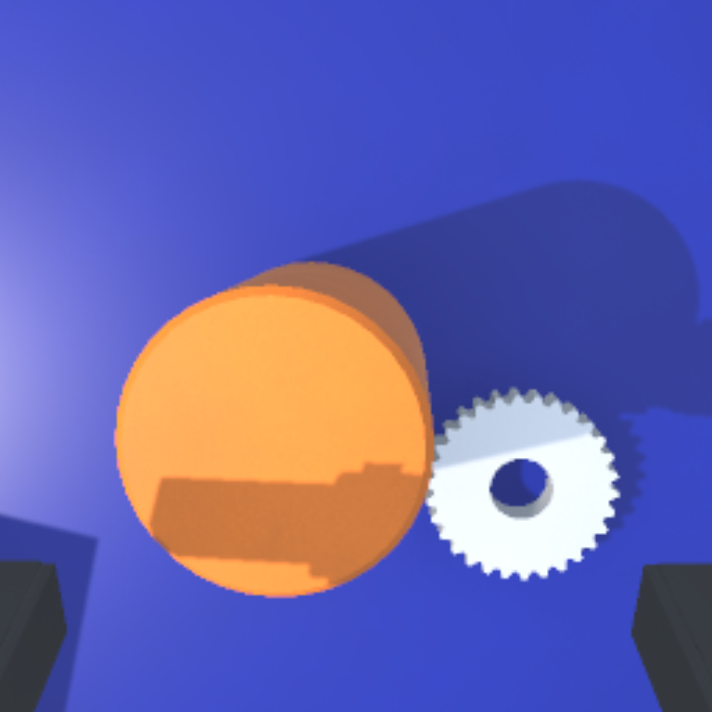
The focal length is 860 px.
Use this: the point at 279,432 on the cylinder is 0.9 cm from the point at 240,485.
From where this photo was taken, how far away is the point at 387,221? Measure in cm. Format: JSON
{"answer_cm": 15.6}

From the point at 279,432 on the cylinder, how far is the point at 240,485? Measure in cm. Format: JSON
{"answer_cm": 0.9}

